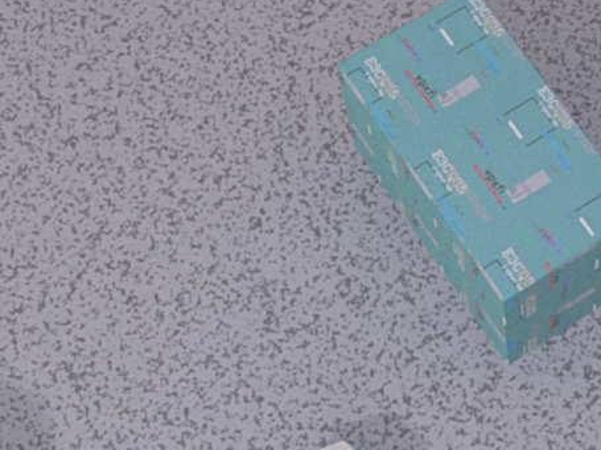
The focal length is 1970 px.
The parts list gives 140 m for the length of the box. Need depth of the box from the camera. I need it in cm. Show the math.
140 m can't be right, so I'll go by the picture.
True span ~ 14.5 cm
Edge pixels: (396, 31), (591, 310)
Span in pixels = sqrt((591 - 396)**2 + (310 - 31)**2) = 340 px
Distance from the camera = focal length * true span / span in pixels = 1970 * 14.5 / 340 = 84.0 cm
